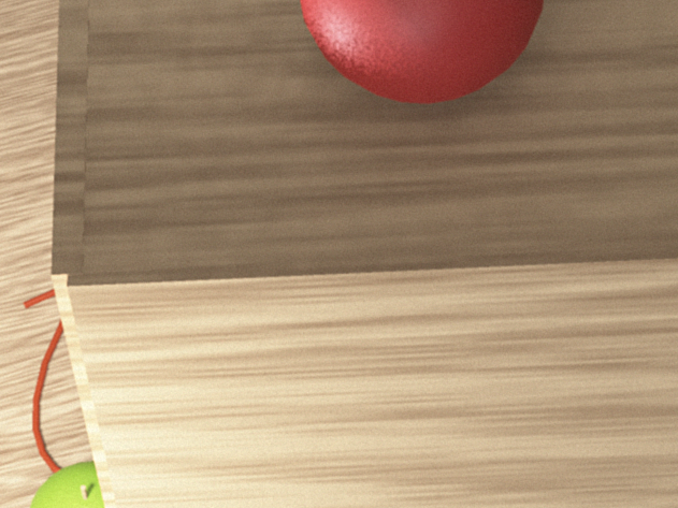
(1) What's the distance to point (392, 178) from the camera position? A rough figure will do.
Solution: Point (392, 178) is at a depth of 34 inches.
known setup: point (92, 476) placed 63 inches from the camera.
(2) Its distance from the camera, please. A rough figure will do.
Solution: Point (92, 476) has a depth from the camera of 63 inches.
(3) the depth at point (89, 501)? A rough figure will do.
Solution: The camera sees point (89, 501) at a depth of 63 inches.
